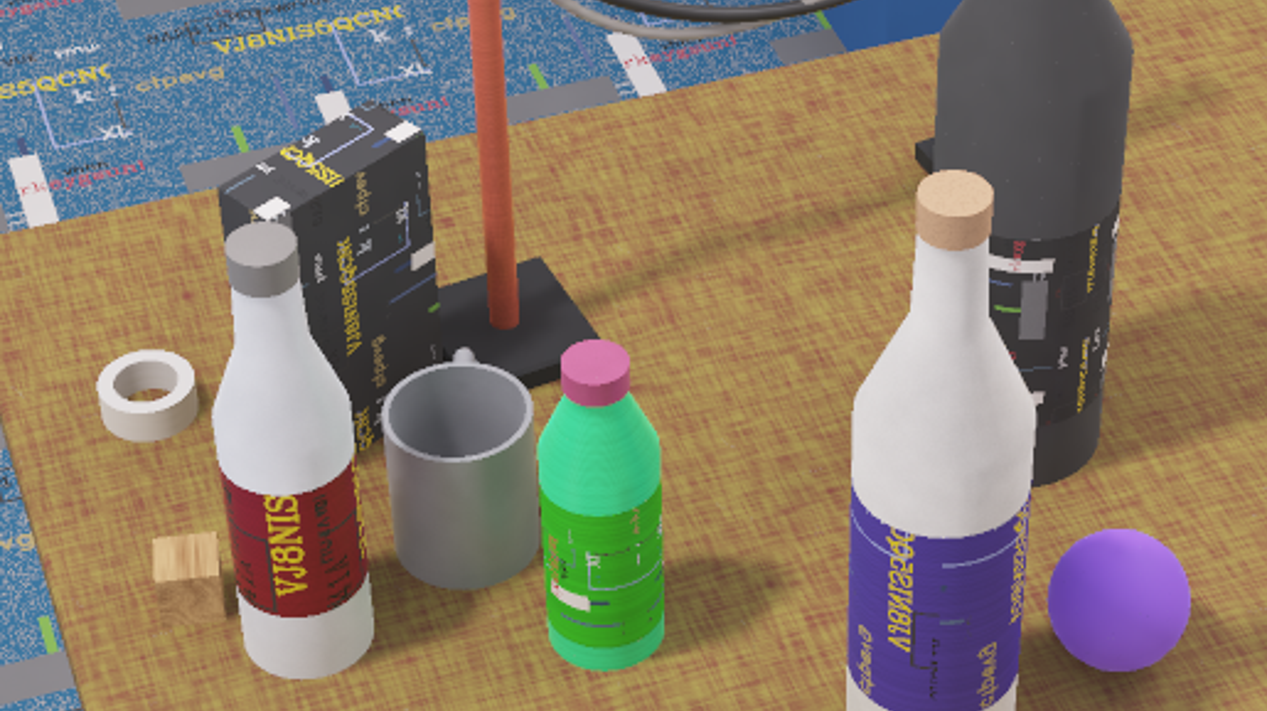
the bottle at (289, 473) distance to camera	1.43 m.
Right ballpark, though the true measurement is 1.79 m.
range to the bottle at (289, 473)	1.79 m.
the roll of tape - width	0.06 m.
